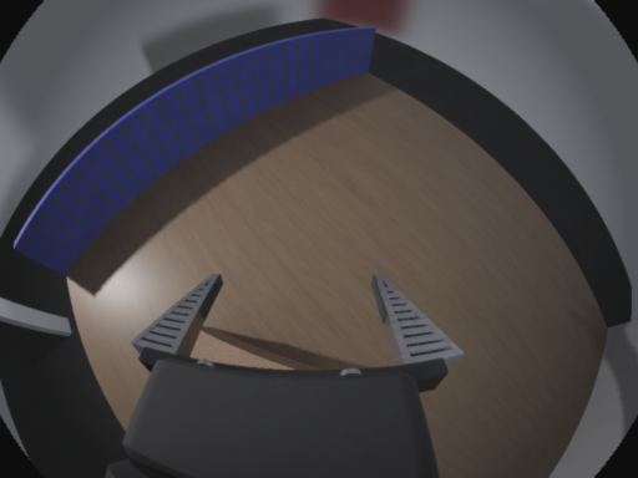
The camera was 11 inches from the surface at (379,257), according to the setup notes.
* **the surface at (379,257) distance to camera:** 11 inches
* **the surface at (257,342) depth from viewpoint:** 9.2 inches
